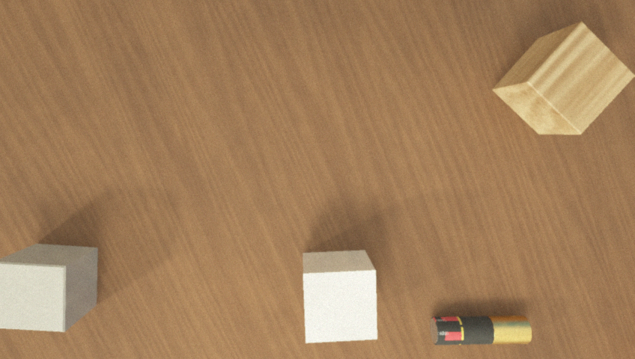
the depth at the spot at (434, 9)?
21.3 centimetres
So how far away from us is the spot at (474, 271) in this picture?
23 centimetres
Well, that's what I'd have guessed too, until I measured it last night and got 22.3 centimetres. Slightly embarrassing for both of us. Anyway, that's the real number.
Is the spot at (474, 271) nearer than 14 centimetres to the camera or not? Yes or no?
no
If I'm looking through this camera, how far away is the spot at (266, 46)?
20.6 centimetres
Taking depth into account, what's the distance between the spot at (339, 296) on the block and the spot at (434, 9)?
14.5 centimetres
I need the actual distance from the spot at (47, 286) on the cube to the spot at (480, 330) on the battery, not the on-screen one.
20.5 centimetres
